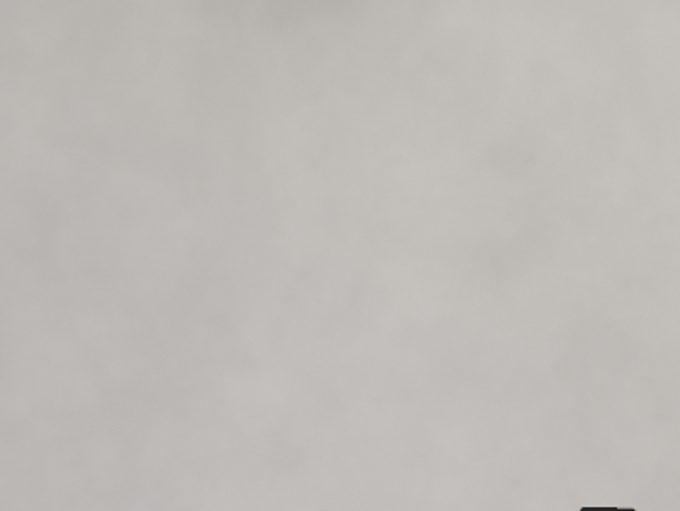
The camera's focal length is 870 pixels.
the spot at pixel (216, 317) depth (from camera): 42 centimeters.
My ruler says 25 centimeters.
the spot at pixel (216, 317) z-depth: 25 centimeters.
